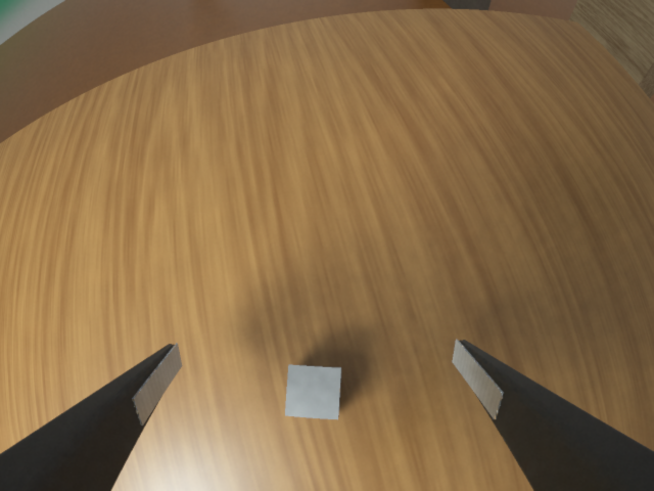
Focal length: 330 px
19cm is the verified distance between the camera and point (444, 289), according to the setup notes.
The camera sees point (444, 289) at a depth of 19cm.
